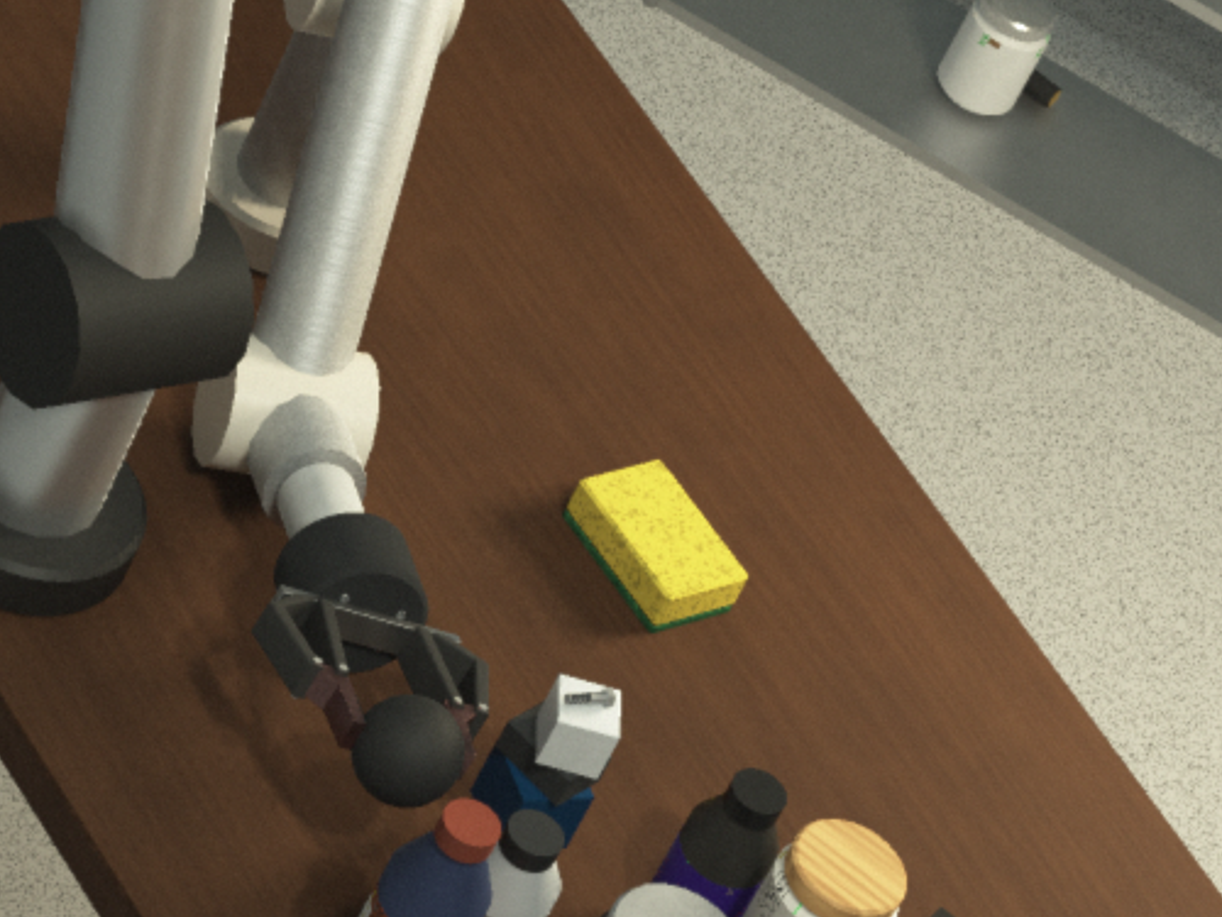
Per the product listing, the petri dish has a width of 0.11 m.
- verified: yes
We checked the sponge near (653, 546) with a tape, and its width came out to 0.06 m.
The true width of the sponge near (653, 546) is 0.06 m.
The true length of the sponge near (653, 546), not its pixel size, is 0.09 m.
